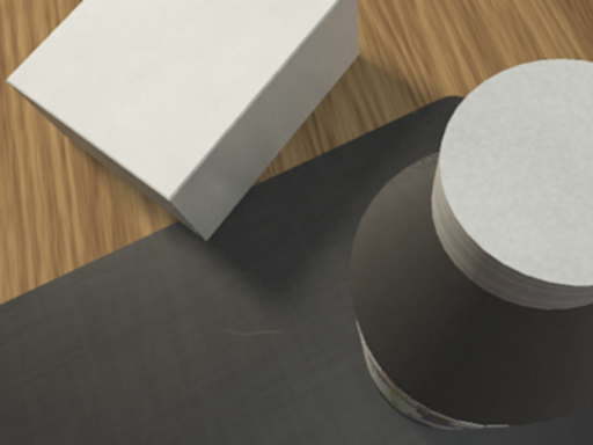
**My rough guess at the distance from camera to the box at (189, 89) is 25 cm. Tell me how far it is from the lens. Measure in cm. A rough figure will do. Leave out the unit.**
22

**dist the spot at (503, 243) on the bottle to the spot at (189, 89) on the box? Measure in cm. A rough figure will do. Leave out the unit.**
18

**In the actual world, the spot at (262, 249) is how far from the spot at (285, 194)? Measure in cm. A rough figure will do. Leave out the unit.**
3

